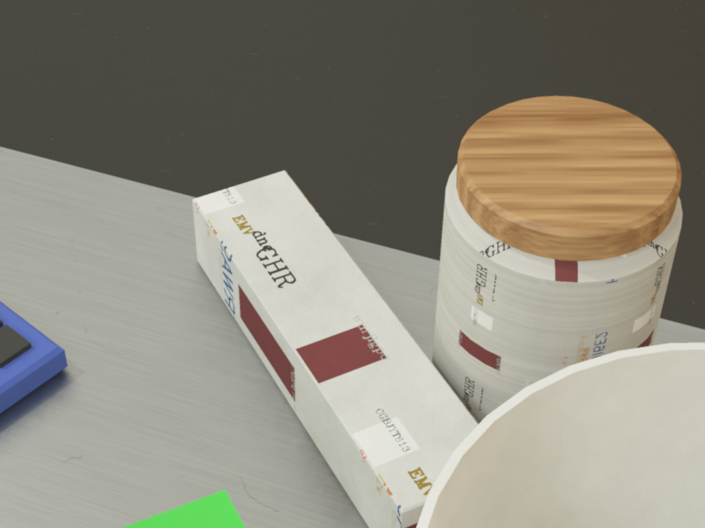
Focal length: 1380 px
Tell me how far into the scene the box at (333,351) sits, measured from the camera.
around 21.4 in
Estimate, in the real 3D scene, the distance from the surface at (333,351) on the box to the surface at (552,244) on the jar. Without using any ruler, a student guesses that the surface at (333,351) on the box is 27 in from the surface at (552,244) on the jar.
around 4.4 in
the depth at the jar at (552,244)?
around 18.6 in
